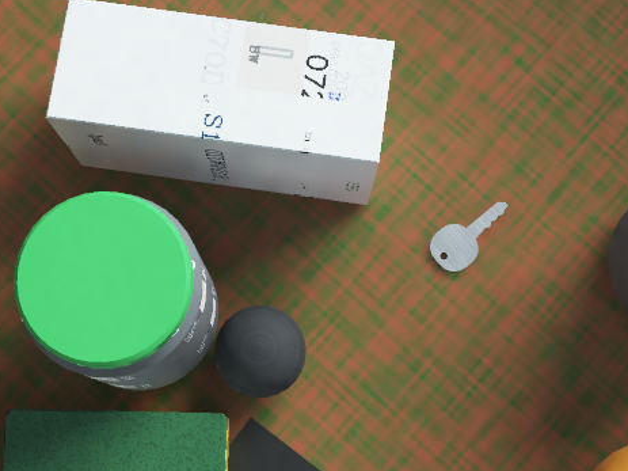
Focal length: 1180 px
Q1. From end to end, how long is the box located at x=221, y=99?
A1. 161 mm

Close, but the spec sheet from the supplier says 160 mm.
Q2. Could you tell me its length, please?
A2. 160 mm

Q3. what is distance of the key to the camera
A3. 648 mm

